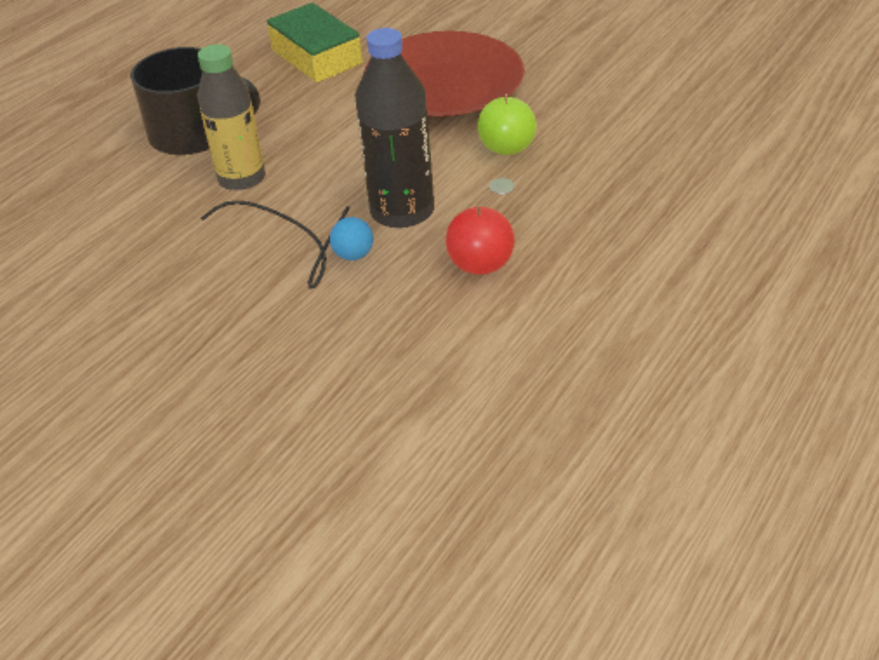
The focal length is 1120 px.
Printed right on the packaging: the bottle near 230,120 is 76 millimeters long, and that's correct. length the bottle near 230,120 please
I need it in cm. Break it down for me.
True span = 7.6 cm (from the question)
Answer: 7.6 cm
